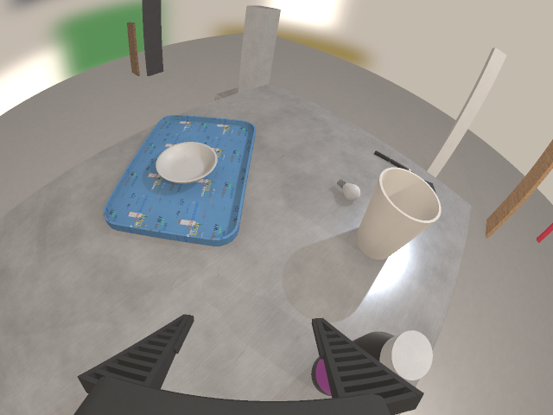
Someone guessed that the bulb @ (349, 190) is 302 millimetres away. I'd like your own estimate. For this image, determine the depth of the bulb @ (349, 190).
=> roughly 343 millimetres
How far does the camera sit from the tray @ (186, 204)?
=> roughly 306 millimetres
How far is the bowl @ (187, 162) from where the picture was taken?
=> roughly 350 millimetres
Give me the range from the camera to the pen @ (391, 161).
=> roughly 437 millimetres
